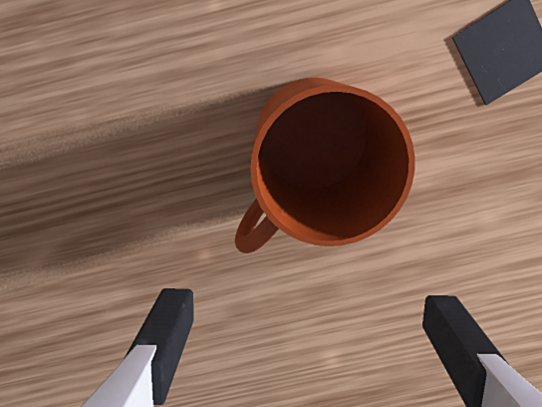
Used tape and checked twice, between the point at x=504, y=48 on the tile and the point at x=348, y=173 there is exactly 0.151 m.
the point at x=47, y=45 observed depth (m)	0.36
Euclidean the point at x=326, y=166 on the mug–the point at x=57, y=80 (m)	0.221
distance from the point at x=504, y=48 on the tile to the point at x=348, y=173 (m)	0.151
